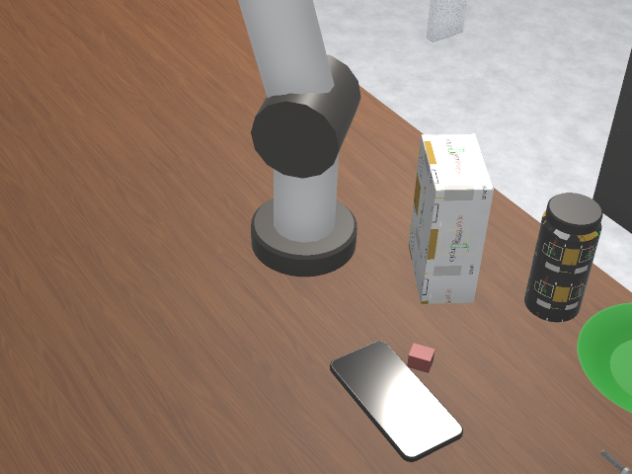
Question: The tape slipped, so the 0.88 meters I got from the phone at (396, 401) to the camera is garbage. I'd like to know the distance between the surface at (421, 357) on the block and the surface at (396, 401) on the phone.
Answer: 0.062 meters.

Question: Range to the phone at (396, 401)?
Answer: 1.08 meters.

